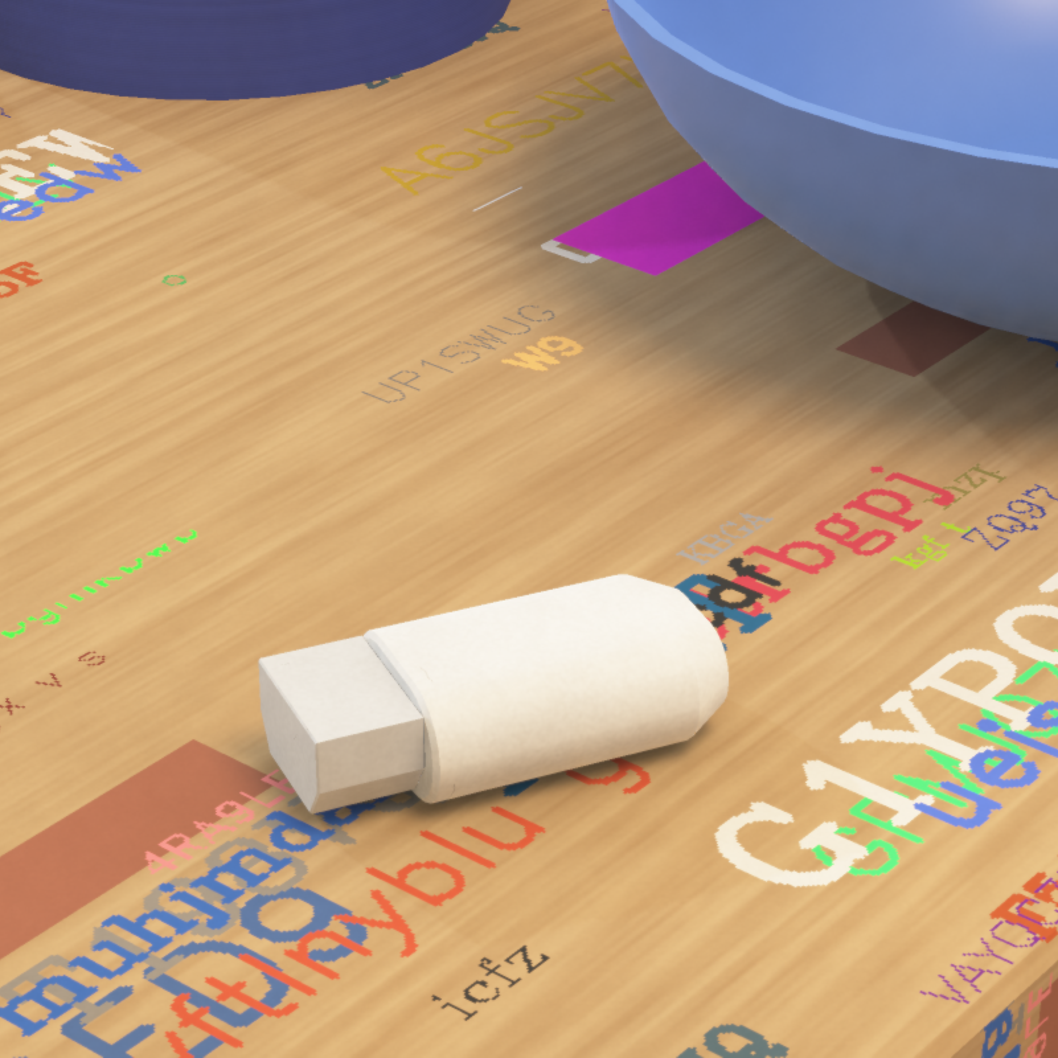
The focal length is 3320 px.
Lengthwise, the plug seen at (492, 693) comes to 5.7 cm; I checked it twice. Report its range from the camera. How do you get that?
Actual size ≈ 5.7 cm, as given
Opposite edges: (268, 746), (721, 644)
Apparent size = √((721 - 268)² + (746 - 644)²) = 464 px
Depth = focal length · actual size / apparent size = 3320 · 5.7 / 464 = 40.8 cm
